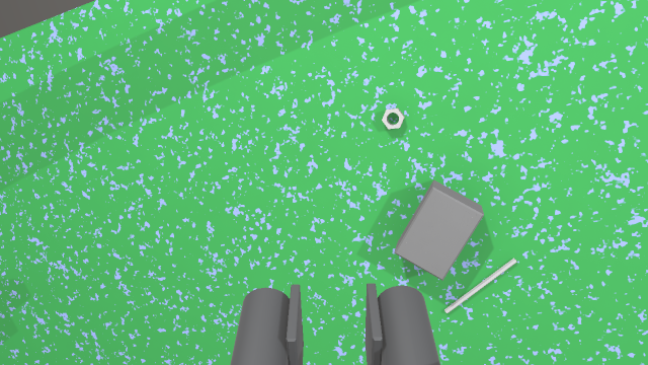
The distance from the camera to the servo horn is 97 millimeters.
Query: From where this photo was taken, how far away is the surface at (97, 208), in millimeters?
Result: 505
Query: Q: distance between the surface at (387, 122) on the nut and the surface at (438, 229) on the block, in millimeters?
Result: 97
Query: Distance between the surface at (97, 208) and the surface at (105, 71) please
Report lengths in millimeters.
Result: 136
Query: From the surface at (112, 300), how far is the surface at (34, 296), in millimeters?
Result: 97
